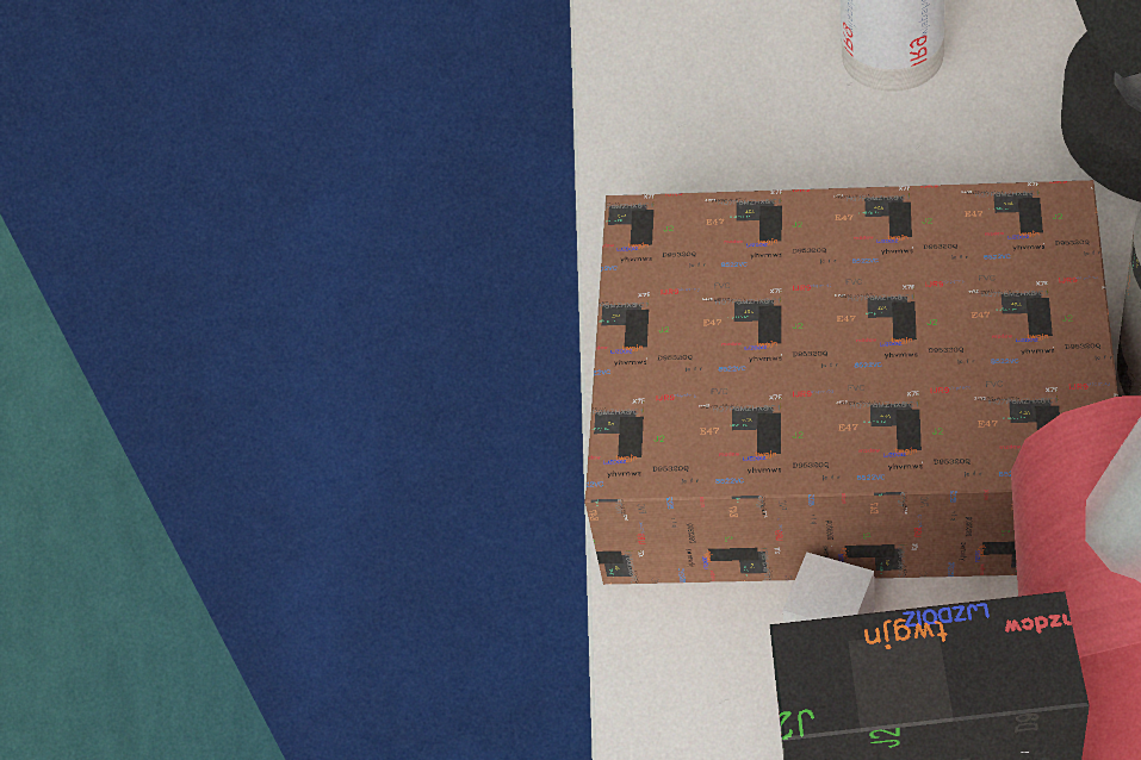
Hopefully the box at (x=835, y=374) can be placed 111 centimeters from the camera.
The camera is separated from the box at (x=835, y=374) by 85 centimeters.
